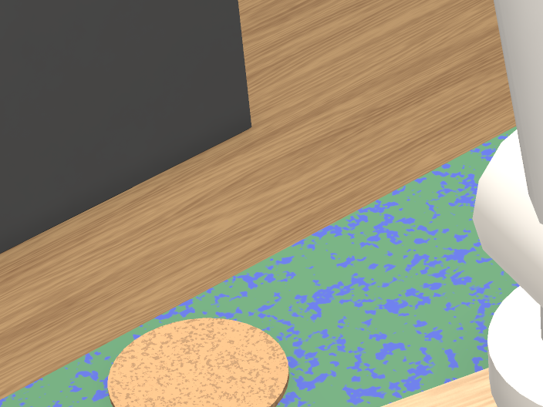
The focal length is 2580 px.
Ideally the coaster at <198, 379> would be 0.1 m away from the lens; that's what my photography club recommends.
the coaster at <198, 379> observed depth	1.4 m
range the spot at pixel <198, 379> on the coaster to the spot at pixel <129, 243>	1.6 m
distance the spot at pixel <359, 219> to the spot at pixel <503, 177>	0.2 m
